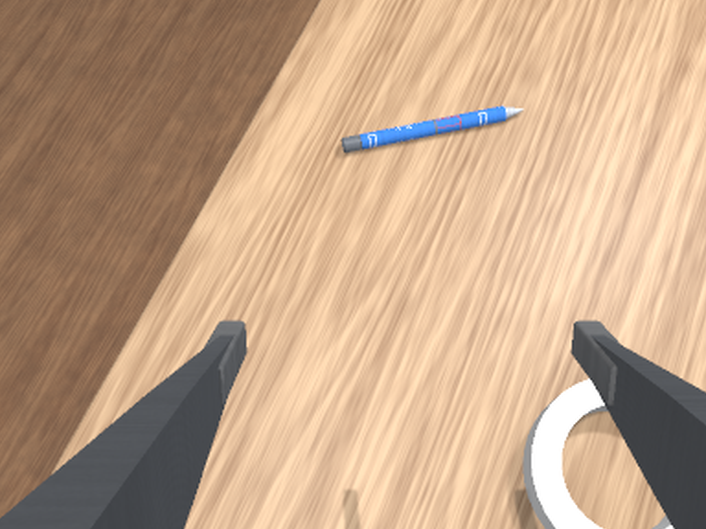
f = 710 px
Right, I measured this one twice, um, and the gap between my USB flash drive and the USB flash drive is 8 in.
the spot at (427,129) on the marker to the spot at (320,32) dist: 4.9 in
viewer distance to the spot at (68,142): 63.5 in
